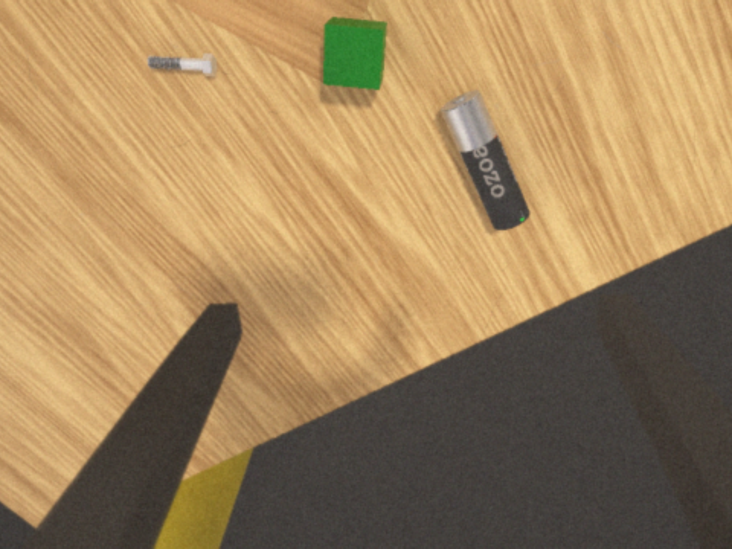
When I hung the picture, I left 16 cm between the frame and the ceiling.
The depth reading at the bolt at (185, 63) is 30 cm.
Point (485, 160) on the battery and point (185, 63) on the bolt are 15 cm apart.
